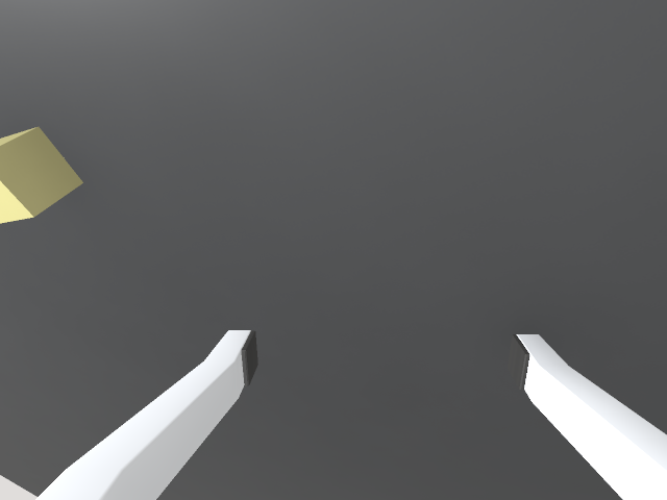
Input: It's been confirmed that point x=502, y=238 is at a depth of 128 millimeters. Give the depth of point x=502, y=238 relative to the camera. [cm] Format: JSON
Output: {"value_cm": 12.8}
